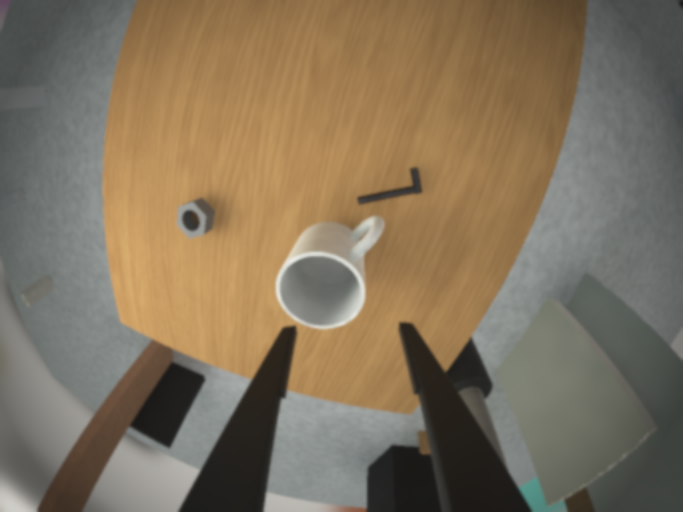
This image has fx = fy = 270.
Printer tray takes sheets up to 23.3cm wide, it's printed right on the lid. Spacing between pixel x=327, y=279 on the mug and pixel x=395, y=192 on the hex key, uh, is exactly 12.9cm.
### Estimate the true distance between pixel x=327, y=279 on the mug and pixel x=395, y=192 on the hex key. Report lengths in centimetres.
It comes to 12.9cm.

